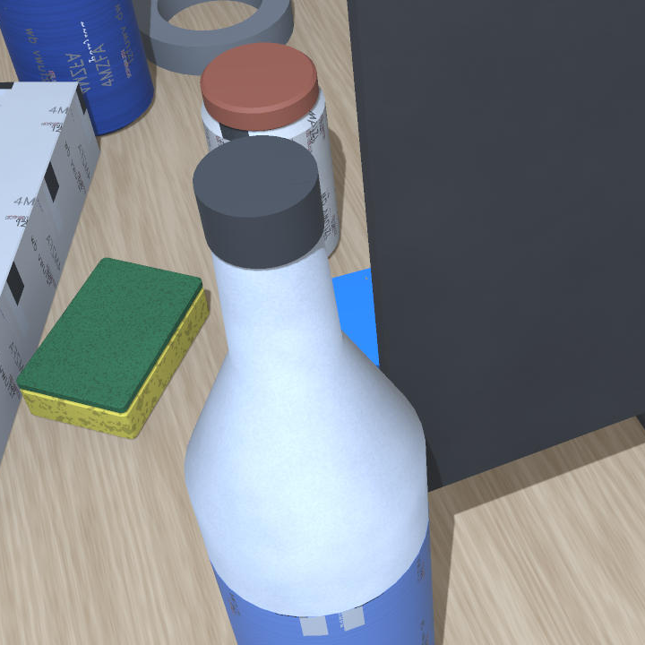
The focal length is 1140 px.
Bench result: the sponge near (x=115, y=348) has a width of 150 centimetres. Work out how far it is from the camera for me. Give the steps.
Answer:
150 centimetres can't be right, so I'll go by the picture.
Real span ≈ 6.8 cm
Endpoints: (63, 314), (171, 378)
Span in the image = √((171 - 63)² + (378 - 314)²) = 126 px
Depth = focal length × real span / span in the image = 1140 × 6.8 / 126 = 61.5 cm
